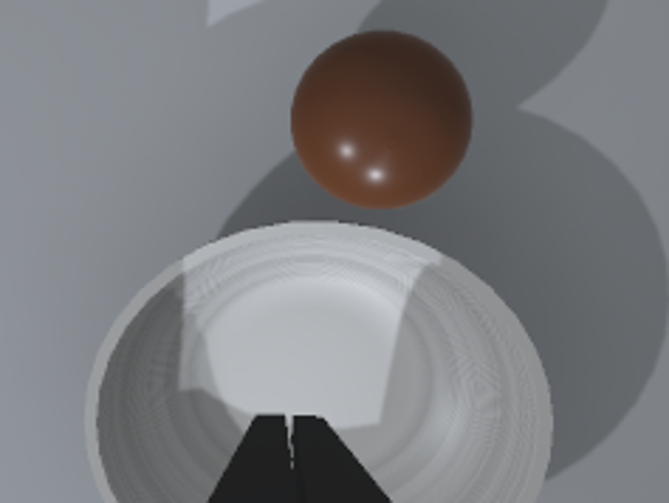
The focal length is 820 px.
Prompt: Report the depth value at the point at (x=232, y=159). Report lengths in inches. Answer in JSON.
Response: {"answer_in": 8.1}

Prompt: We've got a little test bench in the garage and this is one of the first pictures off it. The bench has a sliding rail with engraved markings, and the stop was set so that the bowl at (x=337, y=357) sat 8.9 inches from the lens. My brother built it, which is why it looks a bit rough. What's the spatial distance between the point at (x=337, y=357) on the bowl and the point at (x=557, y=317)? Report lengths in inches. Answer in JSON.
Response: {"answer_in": 2.3}

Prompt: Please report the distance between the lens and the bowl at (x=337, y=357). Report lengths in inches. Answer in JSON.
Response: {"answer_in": 8.9}

